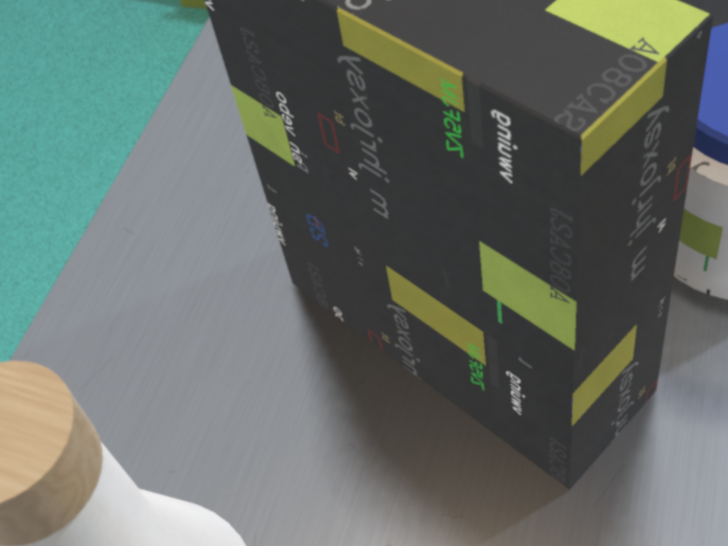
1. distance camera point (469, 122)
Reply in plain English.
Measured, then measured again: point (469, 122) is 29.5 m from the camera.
About 29.5 centimetres, going by the photo. Is 29.5 m a typo?
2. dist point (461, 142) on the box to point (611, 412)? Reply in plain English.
I'd say 15.1 centimetres.
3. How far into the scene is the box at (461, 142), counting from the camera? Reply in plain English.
Somewhere near 30.5 centimetres.
